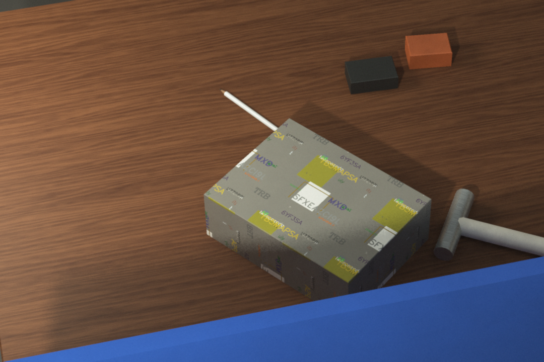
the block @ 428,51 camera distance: 2.34 m
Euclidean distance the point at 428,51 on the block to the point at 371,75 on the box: 0.1 m
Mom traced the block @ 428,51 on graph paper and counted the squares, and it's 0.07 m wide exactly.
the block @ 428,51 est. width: 0.07 m
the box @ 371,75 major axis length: 0.08 m
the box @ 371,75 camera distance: 2.4 m
